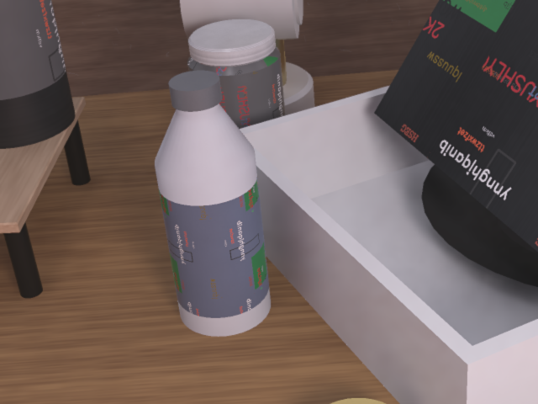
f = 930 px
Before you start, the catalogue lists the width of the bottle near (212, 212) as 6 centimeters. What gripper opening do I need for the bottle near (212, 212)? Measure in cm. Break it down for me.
Actual span = 6.0 cm (given)
No estimate is needed, so the answer is 6.0 cm.
